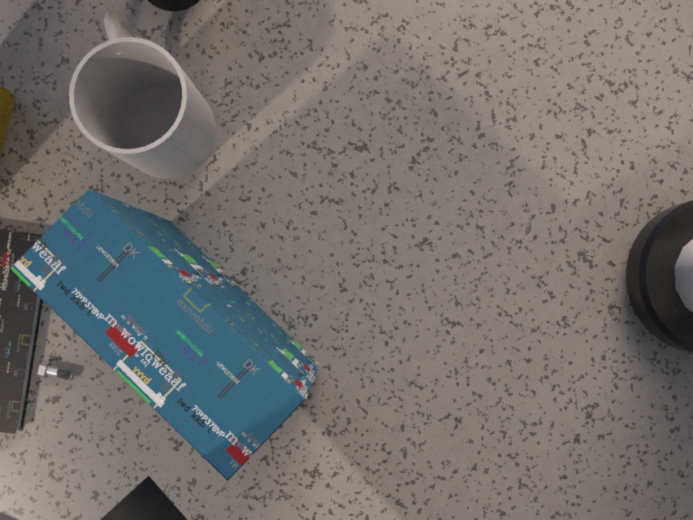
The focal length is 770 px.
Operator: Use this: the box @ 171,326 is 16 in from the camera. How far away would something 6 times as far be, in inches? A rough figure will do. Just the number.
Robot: 96
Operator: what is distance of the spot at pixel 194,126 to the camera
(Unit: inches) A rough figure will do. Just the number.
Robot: 21
